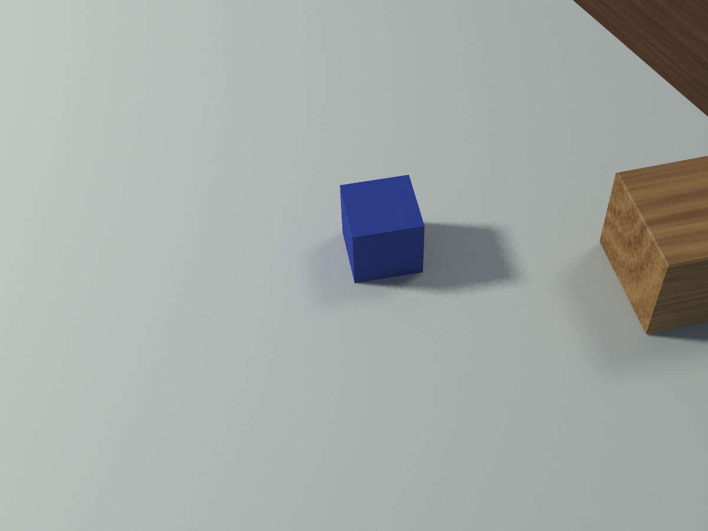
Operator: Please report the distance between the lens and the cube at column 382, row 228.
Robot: 28.4 cm
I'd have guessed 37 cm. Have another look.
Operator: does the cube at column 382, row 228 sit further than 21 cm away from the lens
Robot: Yes
